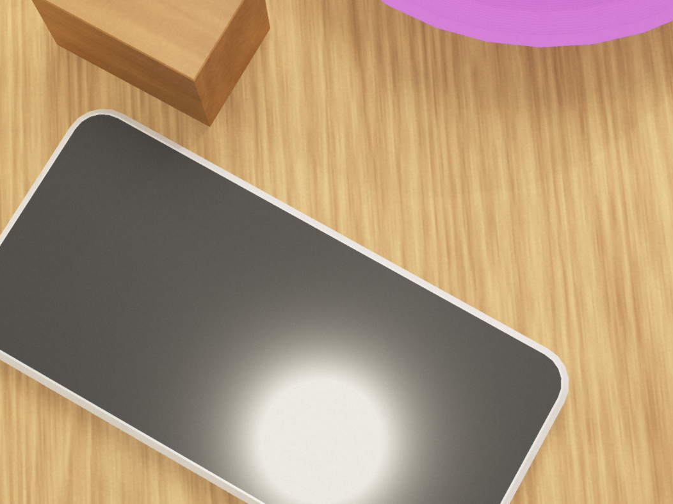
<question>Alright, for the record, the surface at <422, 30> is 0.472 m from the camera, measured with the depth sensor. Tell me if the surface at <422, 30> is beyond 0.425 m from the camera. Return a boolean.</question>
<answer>true</answer>
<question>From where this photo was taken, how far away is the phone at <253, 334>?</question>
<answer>0.441 m</answer>
